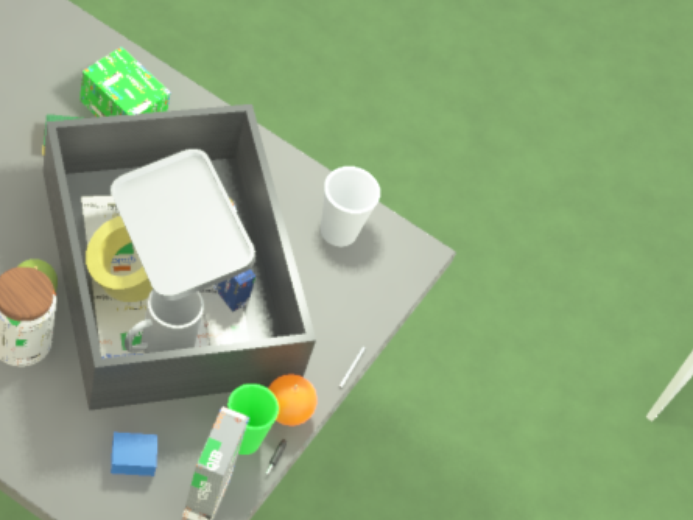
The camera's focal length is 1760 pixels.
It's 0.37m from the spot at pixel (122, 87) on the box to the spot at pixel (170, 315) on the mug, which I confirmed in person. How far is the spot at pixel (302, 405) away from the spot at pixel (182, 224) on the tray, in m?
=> 0.3m
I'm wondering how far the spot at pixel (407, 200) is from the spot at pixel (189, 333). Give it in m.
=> 1.13m
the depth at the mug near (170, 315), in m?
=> 2.47m
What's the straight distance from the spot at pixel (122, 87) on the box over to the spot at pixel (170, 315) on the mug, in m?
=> 0.37m
